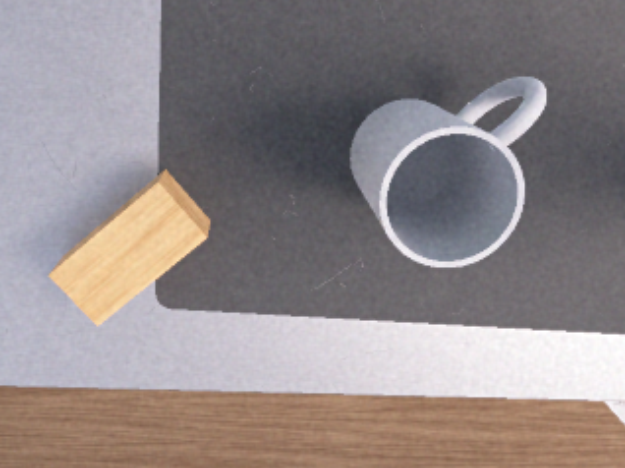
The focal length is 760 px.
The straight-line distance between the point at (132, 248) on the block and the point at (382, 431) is 0.764m.
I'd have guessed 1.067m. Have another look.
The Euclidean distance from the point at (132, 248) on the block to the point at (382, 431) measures 0.764m.
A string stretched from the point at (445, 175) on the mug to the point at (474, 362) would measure 0.127m.
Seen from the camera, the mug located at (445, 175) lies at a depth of 0.457m.
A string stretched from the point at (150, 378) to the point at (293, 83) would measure 0.209m.
